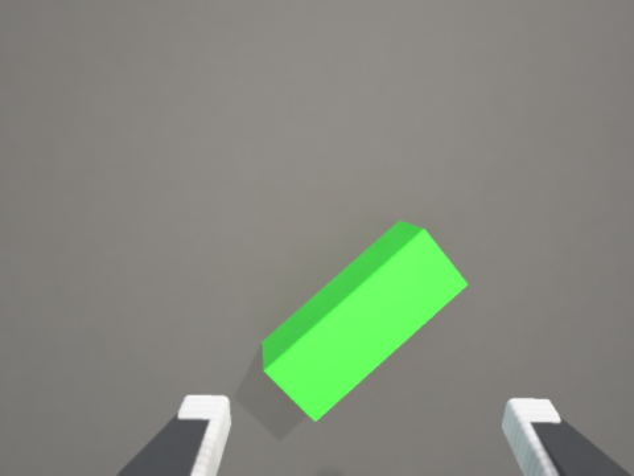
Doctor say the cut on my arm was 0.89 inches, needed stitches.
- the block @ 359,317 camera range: 6.3 inches
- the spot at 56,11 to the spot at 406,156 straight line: 5.5 inches
